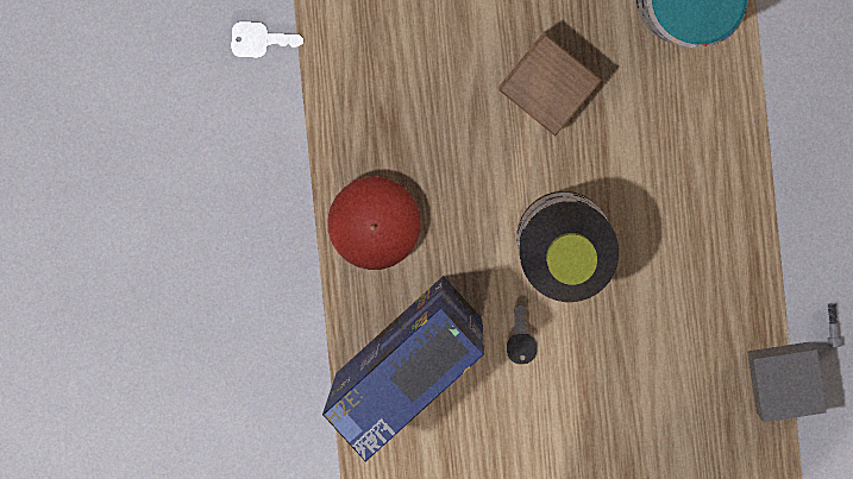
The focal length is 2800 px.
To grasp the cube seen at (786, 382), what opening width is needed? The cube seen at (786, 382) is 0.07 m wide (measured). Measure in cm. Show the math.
Actual span = 7.0 cm (given)
No estimate is needed, so the answer is 7.0 cm.
